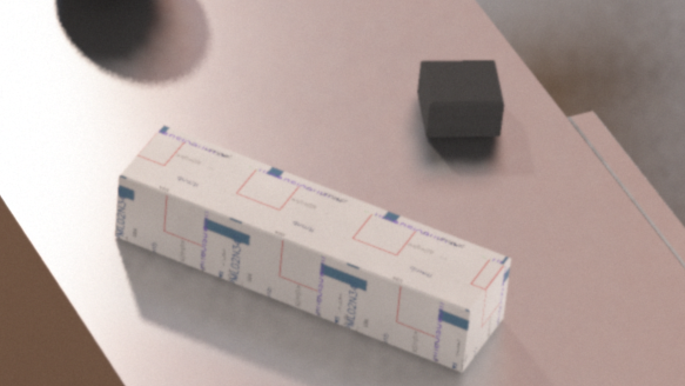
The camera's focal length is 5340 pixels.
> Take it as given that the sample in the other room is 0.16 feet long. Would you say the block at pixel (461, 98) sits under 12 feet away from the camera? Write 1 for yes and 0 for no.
1
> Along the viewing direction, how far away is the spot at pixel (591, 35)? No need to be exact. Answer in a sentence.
The scene depth at the spot at pixel (591, 35) is 9 feet.
